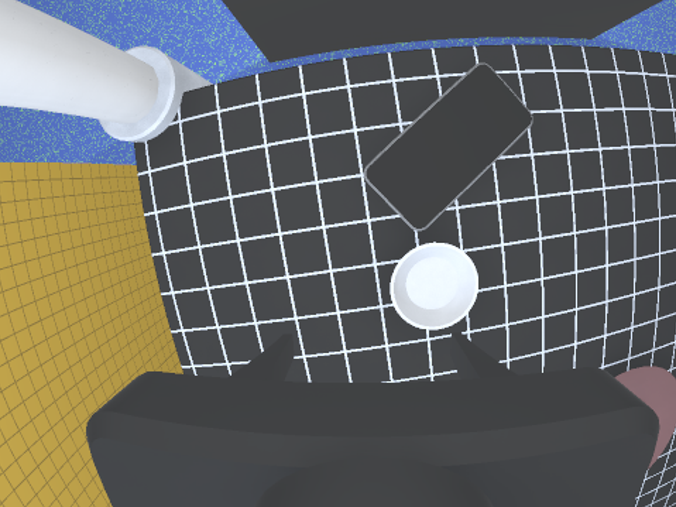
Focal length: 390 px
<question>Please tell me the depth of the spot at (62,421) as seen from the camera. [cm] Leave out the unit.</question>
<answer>43</answer>
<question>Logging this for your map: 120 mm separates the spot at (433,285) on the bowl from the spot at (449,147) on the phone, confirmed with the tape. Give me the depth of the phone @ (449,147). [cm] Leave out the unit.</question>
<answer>30.9</answer>
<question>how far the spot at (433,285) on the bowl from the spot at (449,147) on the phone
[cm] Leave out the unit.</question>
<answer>12</answer>
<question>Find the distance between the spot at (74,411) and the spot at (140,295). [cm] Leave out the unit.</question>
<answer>29.6</answer>
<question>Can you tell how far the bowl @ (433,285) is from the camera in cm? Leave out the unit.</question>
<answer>33.5</answer>
